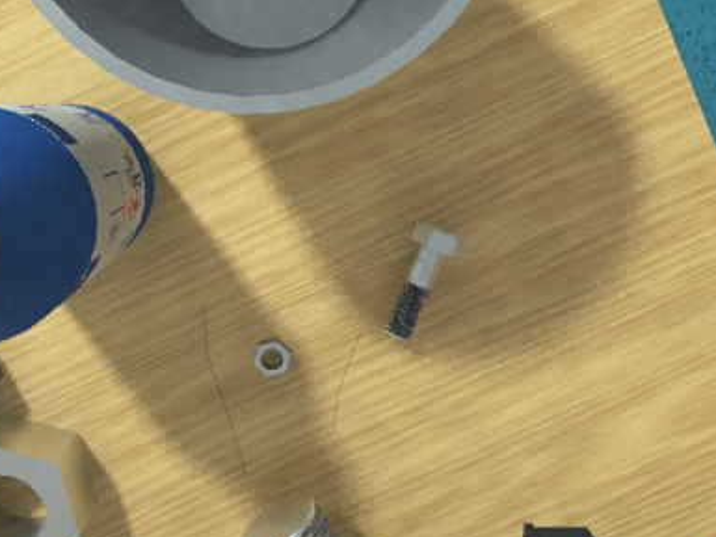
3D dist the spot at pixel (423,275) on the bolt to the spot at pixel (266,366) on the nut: 2.1 inches.
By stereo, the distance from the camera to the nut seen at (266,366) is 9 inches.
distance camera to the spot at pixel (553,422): 9.6 inches.
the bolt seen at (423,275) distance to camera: 8.6 inches.
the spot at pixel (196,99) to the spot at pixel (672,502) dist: 7.9 inches.
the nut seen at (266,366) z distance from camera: 9 inches.
